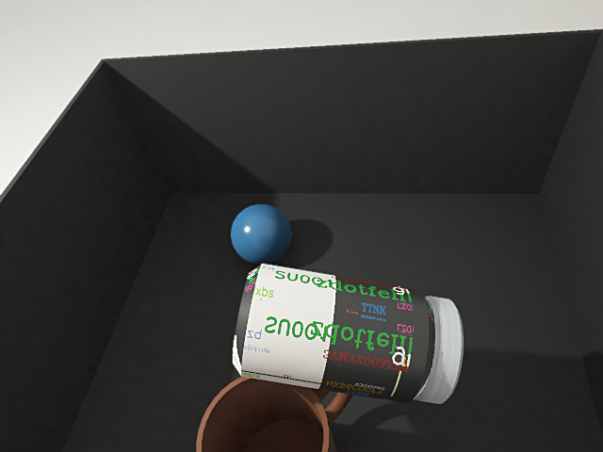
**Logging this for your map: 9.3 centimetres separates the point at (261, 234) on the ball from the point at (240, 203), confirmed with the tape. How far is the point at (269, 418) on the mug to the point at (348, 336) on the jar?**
12.1 centimetres

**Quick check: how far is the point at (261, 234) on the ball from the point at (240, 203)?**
9.3 centimetres

